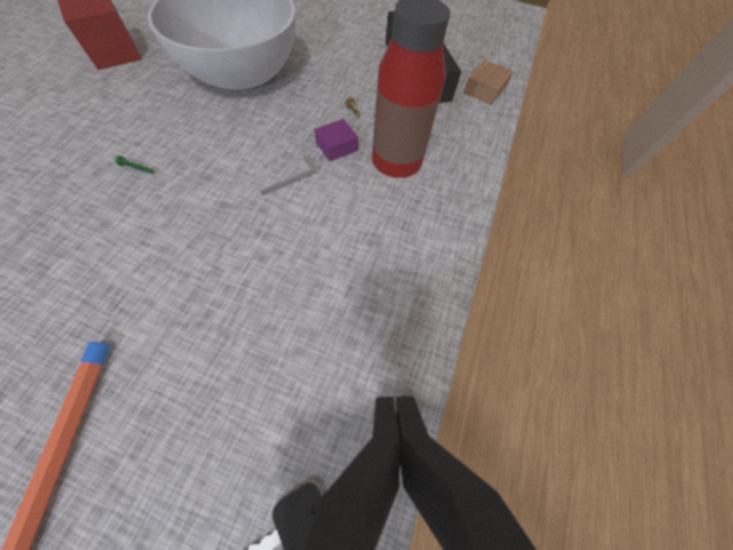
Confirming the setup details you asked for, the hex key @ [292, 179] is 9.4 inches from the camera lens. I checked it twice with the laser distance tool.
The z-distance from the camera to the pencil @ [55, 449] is 5.9 inches.
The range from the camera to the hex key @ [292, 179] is 9.4 inches.
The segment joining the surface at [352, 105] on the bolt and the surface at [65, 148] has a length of 9.2 inches.
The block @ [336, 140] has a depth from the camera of 9.7 inches.
